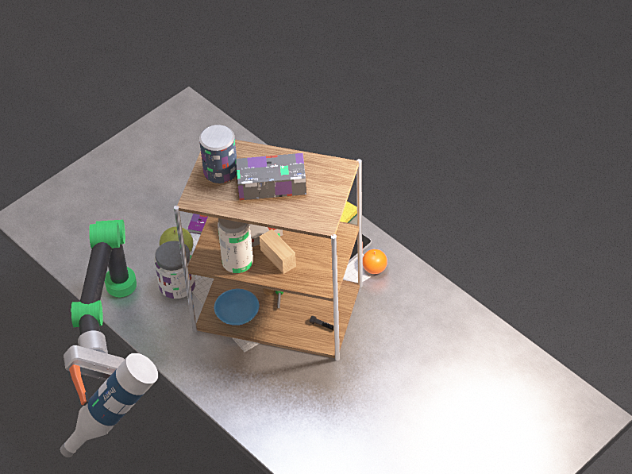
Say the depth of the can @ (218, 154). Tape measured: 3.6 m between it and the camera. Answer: 3.6 m.
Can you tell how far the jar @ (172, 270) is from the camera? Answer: ~4 m.
